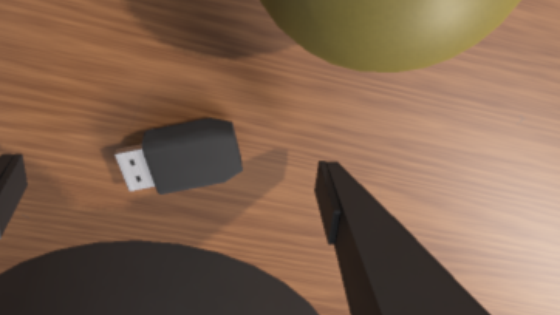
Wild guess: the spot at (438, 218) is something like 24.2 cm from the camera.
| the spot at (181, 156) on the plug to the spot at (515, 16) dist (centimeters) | 10 |
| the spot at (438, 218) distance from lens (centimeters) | 19.4 |
